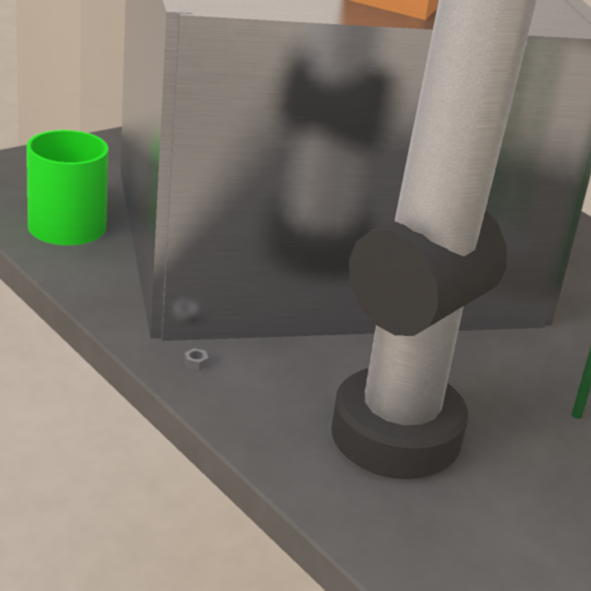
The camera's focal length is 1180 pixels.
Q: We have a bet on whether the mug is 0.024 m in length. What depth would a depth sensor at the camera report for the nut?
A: 0.892 m.
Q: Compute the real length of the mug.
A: 0.101 m.
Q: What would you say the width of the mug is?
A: 0.063 m.
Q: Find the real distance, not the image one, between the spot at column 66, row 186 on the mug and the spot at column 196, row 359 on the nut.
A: 0.209 m.
